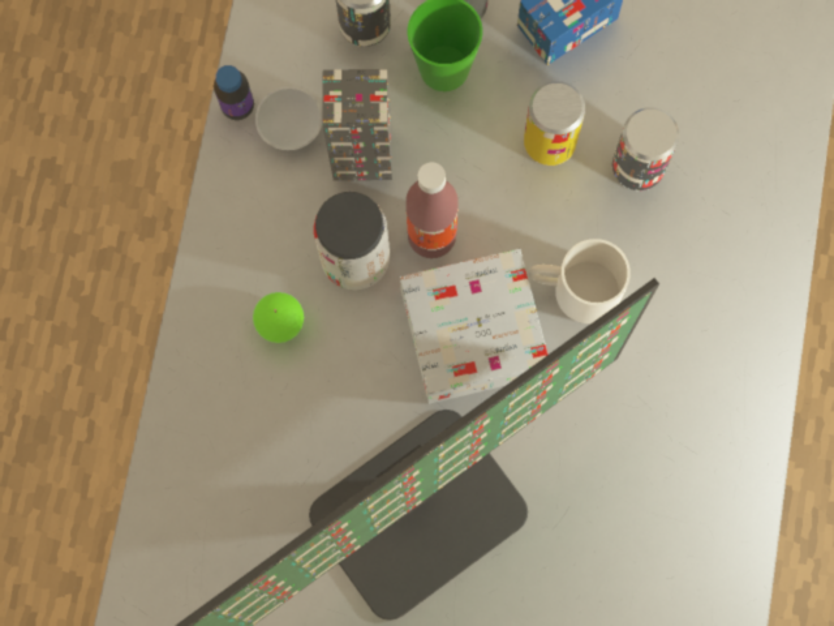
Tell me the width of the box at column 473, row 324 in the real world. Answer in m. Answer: 0.15m.
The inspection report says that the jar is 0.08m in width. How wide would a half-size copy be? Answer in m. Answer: 0.04m.
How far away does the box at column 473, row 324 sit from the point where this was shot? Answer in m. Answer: 1.76m.
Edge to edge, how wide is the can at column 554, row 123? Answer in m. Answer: 0.06m.
